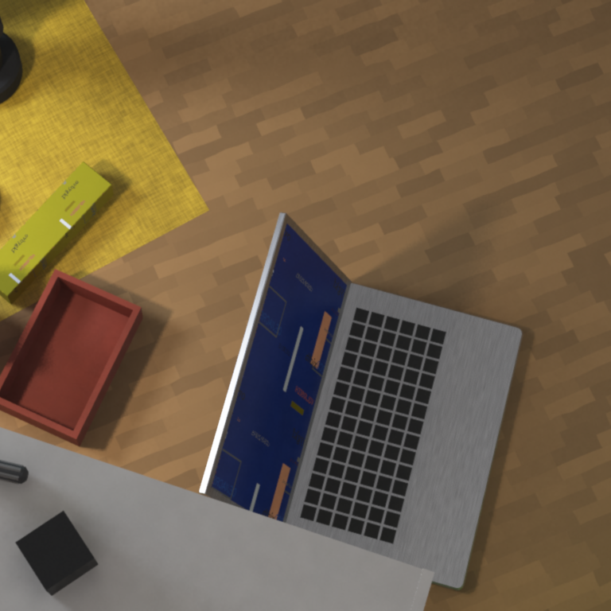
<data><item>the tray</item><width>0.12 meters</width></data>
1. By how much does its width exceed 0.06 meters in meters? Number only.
0.06
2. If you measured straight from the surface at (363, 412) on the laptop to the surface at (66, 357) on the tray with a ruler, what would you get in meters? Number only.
0.36
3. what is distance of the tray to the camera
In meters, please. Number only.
1.82
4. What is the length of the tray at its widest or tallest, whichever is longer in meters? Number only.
0.18
